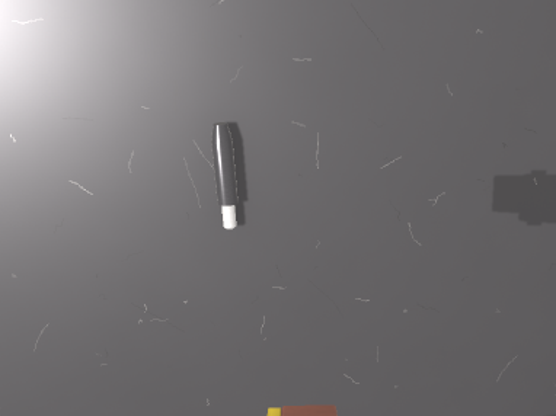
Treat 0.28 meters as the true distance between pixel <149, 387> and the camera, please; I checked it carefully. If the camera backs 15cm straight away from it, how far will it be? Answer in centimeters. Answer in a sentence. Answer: It works out to 43cm.
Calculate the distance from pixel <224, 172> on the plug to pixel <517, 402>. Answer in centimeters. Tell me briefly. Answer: 15.8cm
